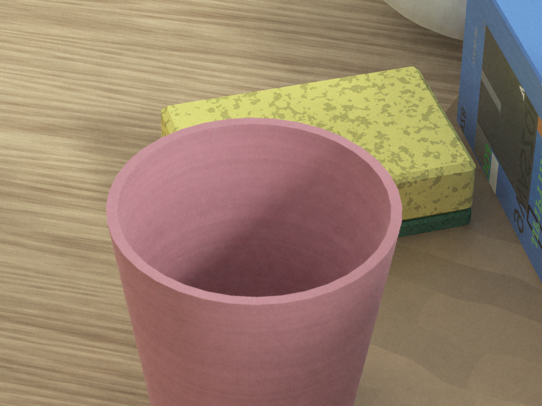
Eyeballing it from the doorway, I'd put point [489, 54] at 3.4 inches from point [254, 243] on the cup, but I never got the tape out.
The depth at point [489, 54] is 26.9 inches.
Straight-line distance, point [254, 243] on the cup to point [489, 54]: 4.7 inches.
